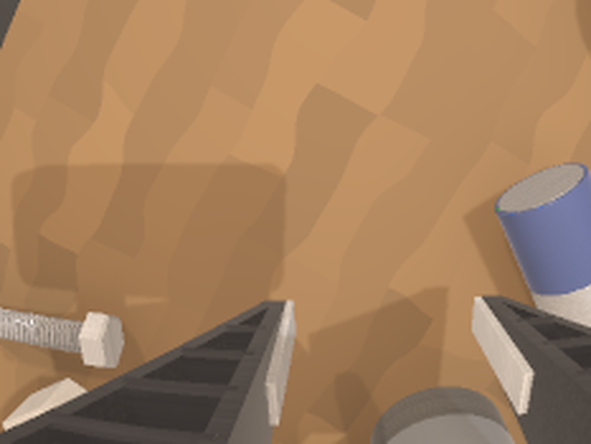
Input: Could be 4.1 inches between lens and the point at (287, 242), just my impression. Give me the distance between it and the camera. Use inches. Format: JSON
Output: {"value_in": 5.3}
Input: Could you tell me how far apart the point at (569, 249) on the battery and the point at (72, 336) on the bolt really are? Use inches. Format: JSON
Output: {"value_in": 5.4}
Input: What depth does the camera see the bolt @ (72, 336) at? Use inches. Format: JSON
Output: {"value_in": 5.3}
